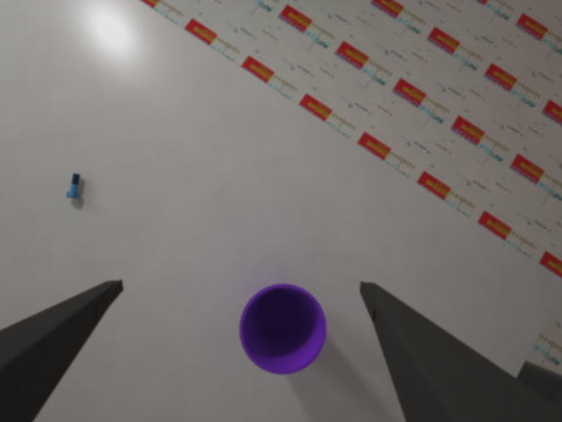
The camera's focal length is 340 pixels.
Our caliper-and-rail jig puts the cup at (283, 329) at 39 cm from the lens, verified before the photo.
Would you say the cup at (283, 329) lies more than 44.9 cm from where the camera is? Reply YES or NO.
NO

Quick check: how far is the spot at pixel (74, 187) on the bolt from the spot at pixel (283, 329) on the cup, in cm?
Straight line: 29.5 cm.

